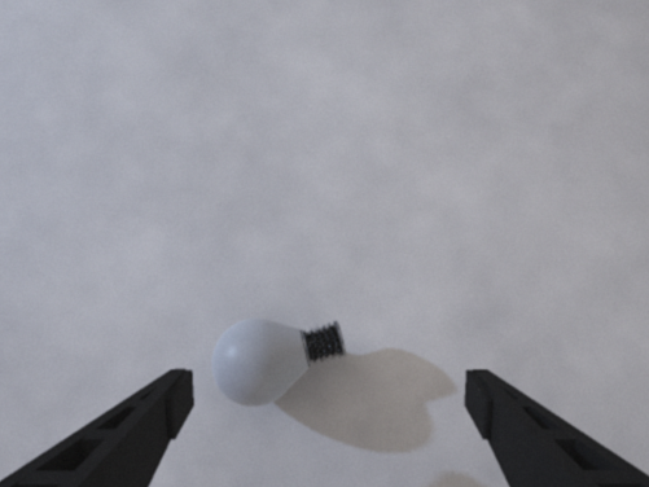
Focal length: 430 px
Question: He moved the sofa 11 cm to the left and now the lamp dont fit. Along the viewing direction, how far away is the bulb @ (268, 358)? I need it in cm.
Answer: 14.3

